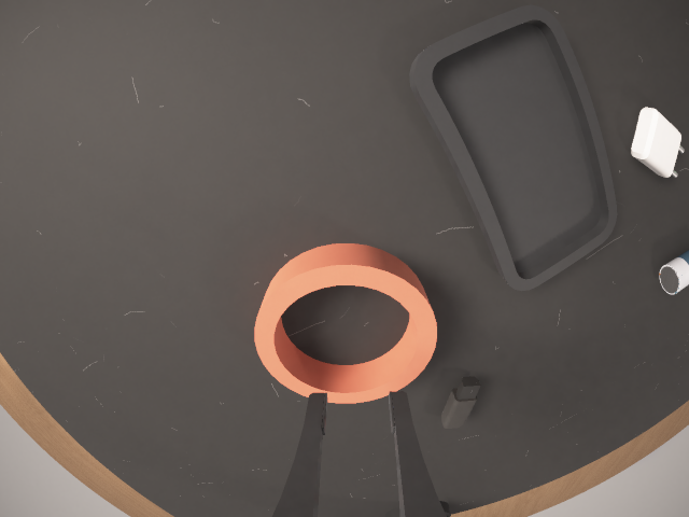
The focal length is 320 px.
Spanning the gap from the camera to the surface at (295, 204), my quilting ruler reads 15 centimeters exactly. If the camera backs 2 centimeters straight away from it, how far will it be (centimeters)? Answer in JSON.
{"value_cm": 17}
